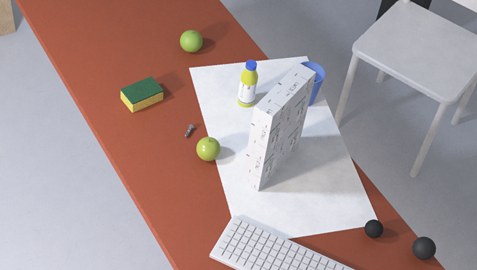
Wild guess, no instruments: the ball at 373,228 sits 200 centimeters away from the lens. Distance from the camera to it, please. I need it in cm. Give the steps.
Real span ≈ 4.4 cm
Opposite edges: (367, 235), (380, 222)
Span in the image = √((380 − 367)² + (235 − 222)²) = 18 px
Focal length ≈ 750 px
Depth = focal length × real span ÷ span in the image = 750 × 4.4 ÷ 18 = 183.3 cm
